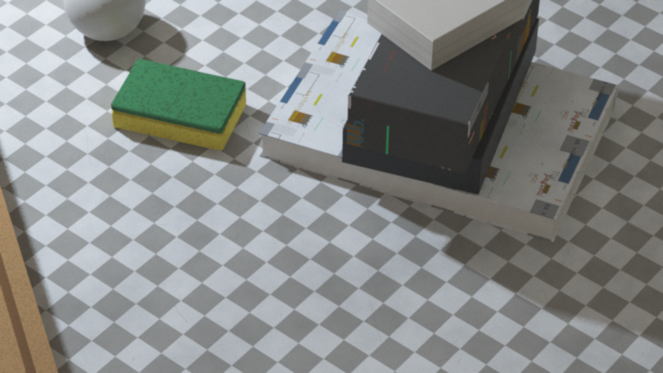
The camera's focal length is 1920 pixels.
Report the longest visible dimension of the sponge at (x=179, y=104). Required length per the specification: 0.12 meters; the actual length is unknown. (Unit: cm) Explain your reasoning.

Distance from the camera ≈ 149.3 cm
Edge pixels: (118, 90), (239, 117)
Apparent span = √((239 − 118)² + (117 − 90)²) = 124 px
Actual span = distance from the camera × apparent span ÷ focal length = 149.3 × 124 ÷ 1920 = 9.6 cm
